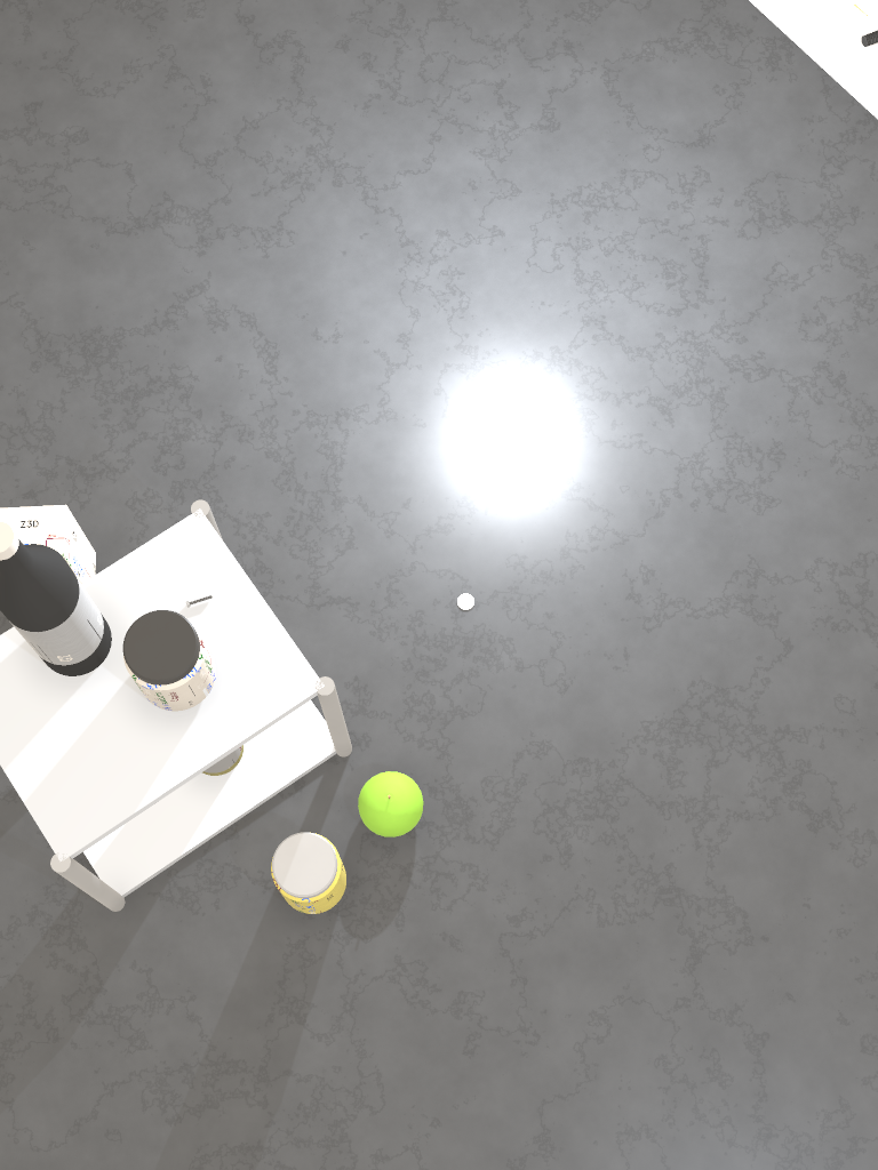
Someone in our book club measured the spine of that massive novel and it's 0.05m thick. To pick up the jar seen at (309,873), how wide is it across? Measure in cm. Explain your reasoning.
Depth: about 175.9 cm
Opposite edges: (278, 888), (339, 857)
Size in the image = sqrt((339 - 278)^2 + (888 - 857)^2) = 68 px
Focal length: about 1610 px
Physical size = depth * size in the image / focal length = 175.9 * 68 / 1610 = 7.4 cm
